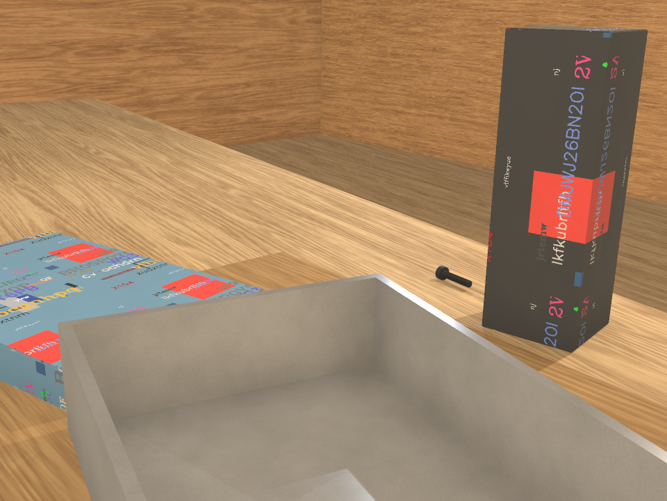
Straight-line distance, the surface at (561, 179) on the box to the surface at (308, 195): 465 millimeters.
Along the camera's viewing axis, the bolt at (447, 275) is 647 millimeters out.
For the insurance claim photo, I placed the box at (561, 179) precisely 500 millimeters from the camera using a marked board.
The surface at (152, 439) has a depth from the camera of 407 millimeters.
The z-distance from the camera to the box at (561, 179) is 500 millimeters.
